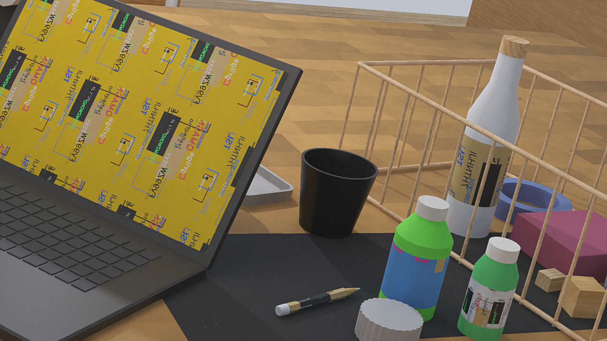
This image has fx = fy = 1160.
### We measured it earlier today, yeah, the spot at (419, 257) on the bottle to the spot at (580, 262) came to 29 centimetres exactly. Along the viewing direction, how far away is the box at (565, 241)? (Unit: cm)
144

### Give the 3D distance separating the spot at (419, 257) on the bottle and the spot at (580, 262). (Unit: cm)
29

